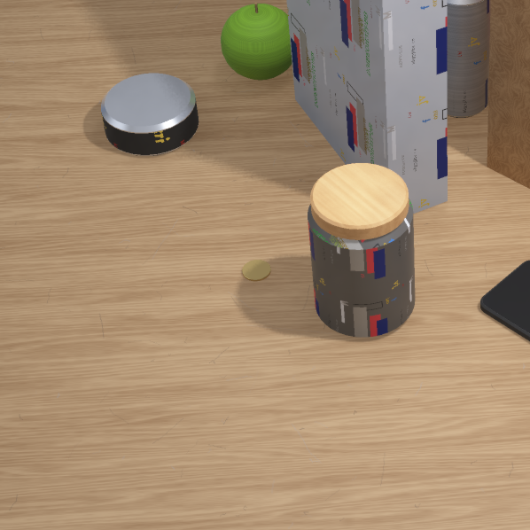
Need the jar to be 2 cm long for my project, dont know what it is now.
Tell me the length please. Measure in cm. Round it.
around 14 cm
